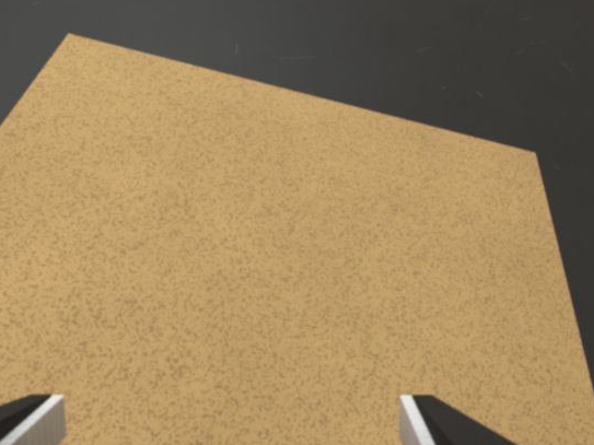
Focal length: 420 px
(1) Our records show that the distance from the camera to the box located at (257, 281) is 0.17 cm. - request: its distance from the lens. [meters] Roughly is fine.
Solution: It looks closer to 0.17 meters, so I'd double-check that 0.17 cm.
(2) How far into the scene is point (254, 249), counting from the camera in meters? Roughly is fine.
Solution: 0.17 meters
